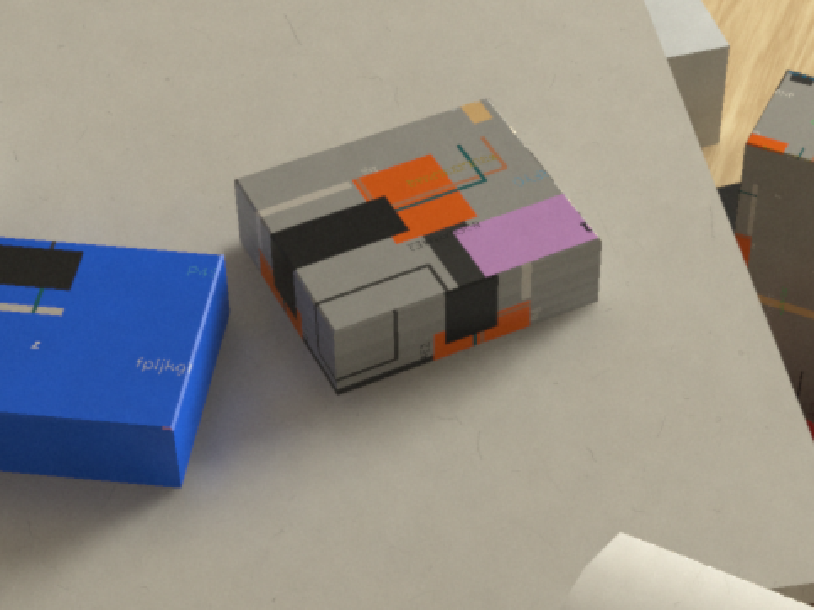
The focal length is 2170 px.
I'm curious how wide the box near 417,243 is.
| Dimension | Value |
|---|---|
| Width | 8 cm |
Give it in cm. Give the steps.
Physical size ≈ 8.0 cm (your figure)
No estimate is needed, so the answer is 8.0 cm.
